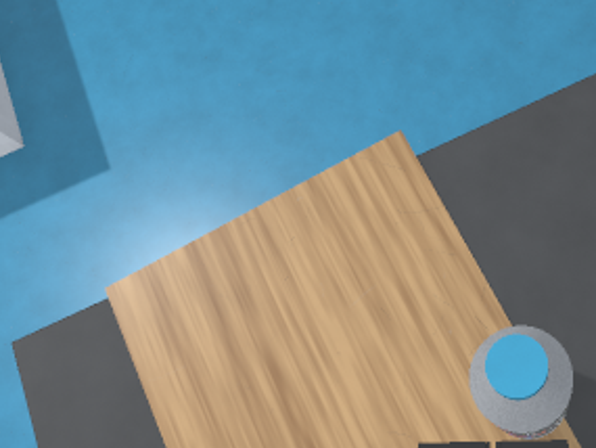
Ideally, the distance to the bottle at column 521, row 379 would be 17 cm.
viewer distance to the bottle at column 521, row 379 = 34.7 cm.
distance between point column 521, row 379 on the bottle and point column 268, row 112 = 126.2 cm.
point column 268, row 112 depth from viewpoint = 156.6 cm.
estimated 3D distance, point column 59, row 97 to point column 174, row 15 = 28.1 cm.
